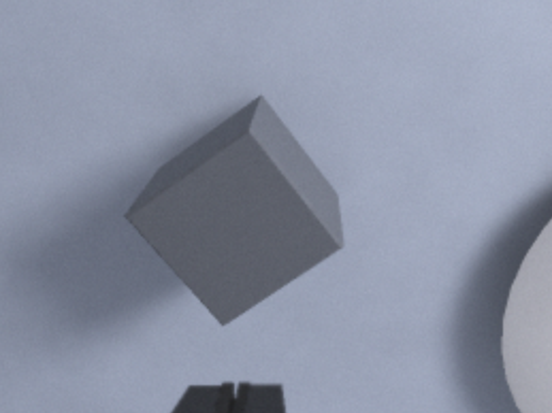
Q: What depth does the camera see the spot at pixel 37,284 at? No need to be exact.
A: 0.27m
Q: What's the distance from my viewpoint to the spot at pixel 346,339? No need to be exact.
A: 0.28m
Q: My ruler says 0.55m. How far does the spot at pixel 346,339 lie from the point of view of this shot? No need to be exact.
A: 0.55m
